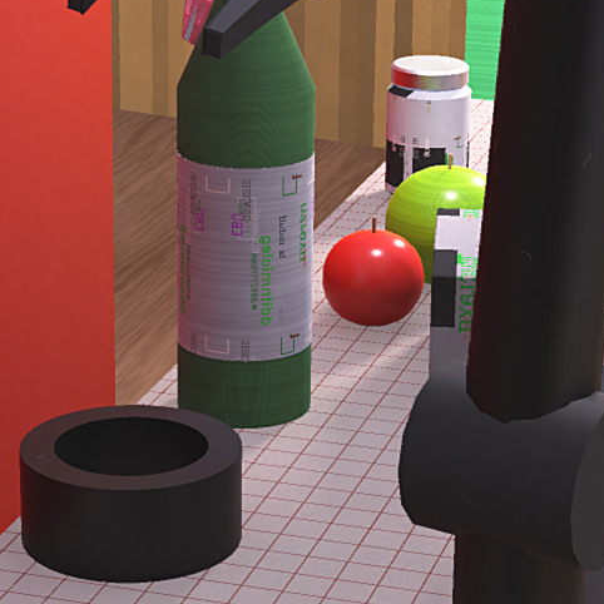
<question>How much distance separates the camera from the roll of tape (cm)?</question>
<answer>109 cm</answer>
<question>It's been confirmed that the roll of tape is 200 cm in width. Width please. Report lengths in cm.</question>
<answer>About 11 cm, going by the photo. Is 200 cm a typo?</answer>
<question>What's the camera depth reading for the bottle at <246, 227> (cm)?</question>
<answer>126 cm</answer>
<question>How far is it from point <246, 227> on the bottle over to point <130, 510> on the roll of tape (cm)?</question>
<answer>22 cm</answer>
